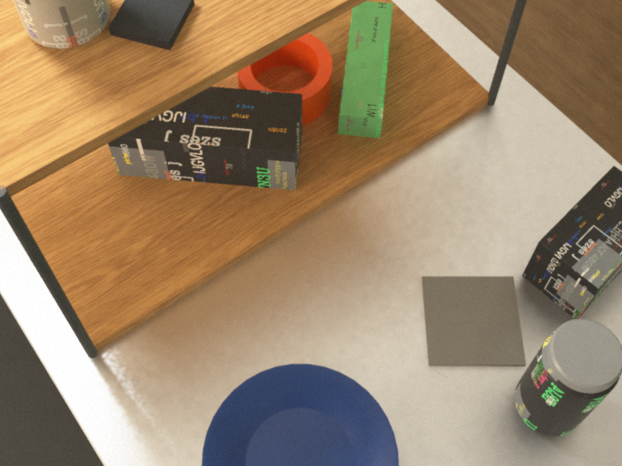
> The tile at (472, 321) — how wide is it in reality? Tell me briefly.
Close to 9 cm.
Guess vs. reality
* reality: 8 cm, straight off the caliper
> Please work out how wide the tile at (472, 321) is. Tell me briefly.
That's given as 8 cm.
